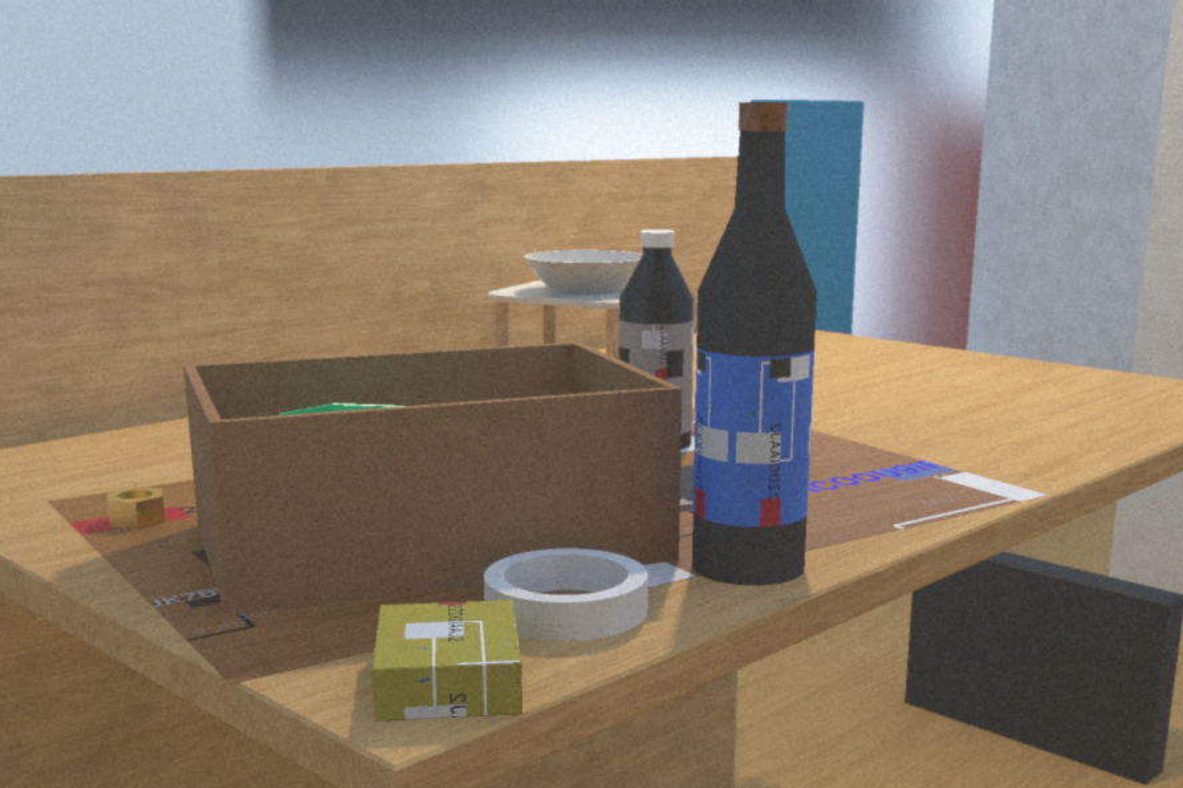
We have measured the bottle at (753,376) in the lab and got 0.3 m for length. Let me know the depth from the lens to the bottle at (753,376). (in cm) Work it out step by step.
Actual size ≈ 30.0 cm (as stated)
Edges: (745, 584), (765, 102)
Size in the image = √((765 - 745)² + (584 - 102)²) = 482 px
Focal length ≈ 1350 px
Depth = focal length × actual size / size in the image = 1350 × 30.0 / 482 = 84.0 cm
